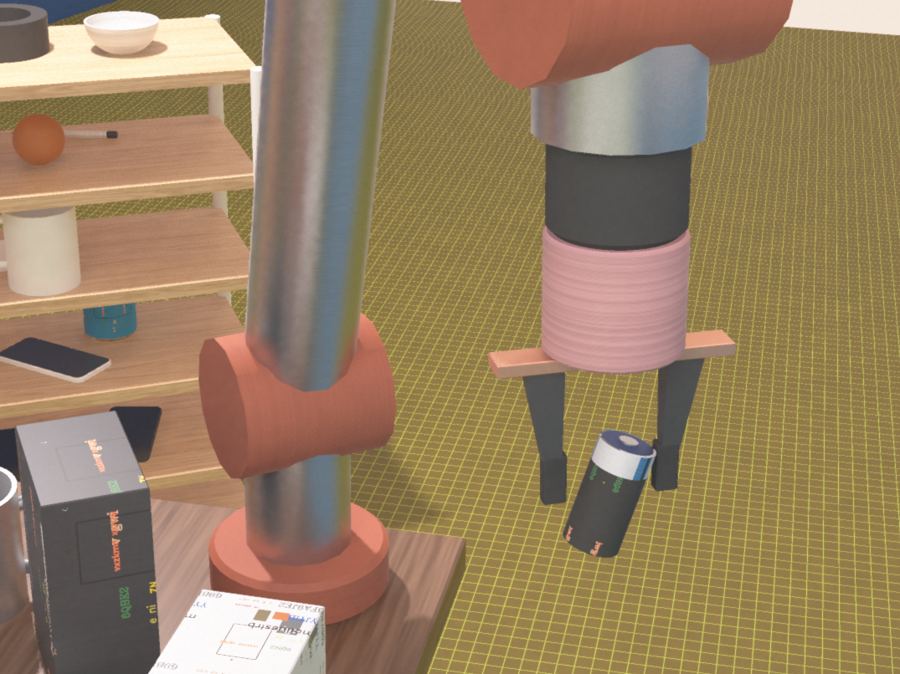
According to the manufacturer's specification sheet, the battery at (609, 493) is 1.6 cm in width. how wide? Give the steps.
Actual size: about 1.6 cm, as given
So the width is 1.6 cm.
